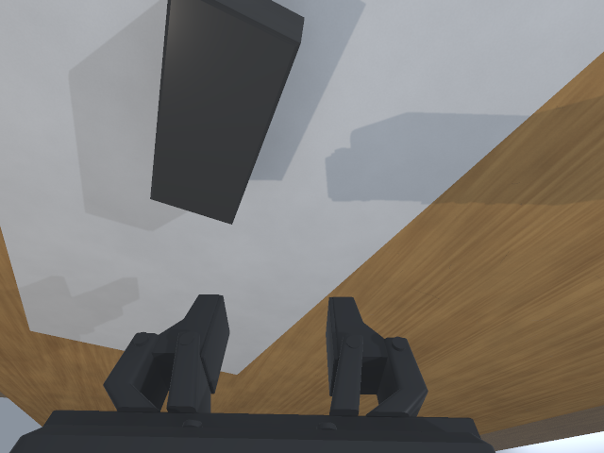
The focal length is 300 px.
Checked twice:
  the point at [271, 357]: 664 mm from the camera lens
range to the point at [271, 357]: 664 mm.
